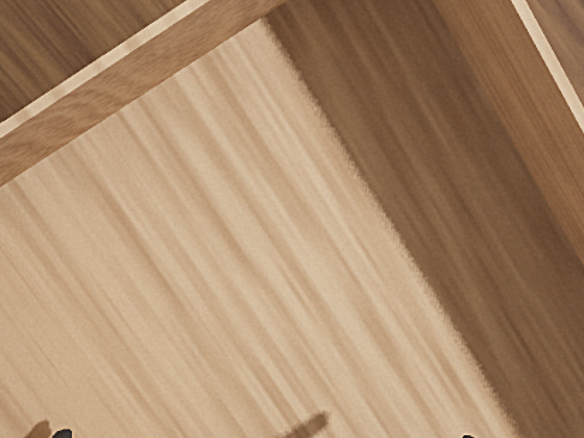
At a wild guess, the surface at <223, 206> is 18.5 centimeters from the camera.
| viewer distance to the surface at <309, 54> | 18.4 centimeters |
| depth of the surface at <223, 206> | 19.6 centimeters |
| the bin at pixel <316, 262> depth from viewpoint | 19.9 centimeters |
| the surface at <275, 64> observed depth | 18.5 centimeters |
